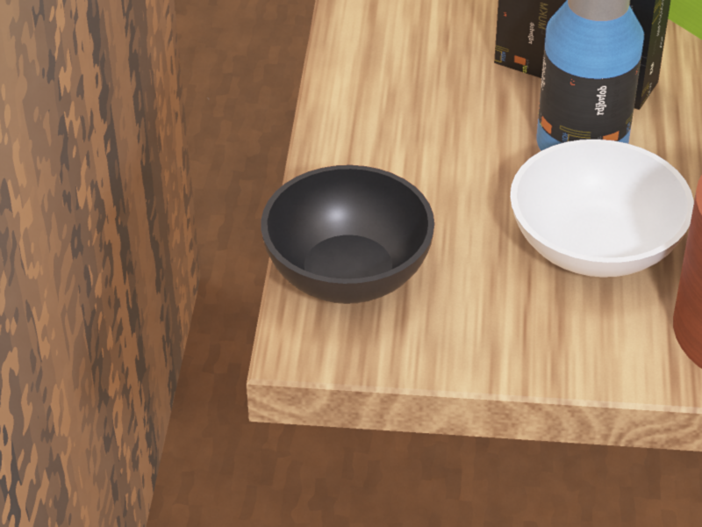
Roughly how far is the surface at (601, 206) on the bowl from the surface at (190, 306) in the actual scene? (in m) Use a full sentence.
In the real scene, the surface at (601, 206) on the bowl and the surface at (190, 306) are separated by 0.902 metres, point to point.
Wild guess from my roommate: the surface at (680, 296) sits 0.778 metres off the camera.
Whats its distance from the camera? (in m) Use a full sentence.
Along the camera's viewing axis, the surface at (680, 296) is 0.782 metres out.
